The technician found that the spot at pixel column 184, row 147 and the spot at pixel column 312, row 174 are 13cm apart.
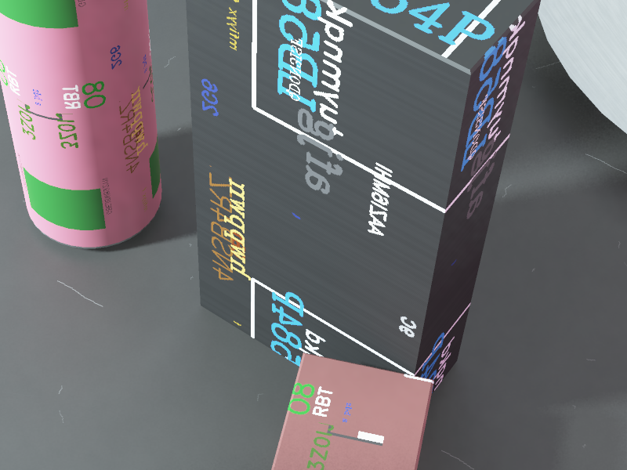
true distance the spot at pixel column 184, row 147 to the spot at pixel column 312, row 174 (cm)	13
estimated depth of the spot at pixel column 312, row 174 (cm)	32
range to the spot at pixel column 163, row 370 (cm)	38
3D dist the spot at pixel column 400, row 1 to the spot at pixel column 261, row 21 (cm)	3
